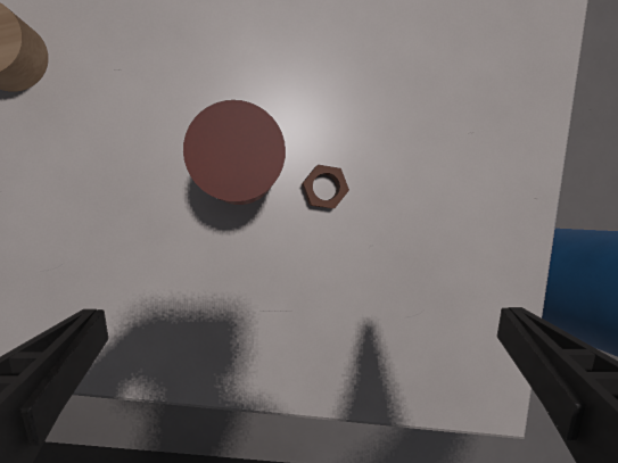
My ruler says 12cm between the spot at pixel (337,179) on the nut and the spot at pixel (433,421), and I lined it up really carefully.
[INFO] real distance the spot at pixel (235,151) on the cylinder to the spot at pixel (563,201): 83.3cm
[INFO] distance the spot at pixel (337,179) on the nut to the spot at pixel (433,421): 12cm
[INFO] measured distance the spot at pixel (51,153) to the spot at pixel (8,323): 7.3cm
